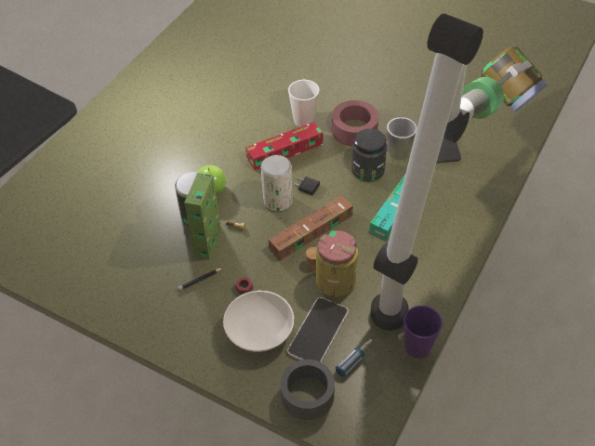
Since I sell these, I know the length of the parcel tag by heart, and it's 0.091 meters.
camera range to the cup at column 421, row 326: 1.6 meters.
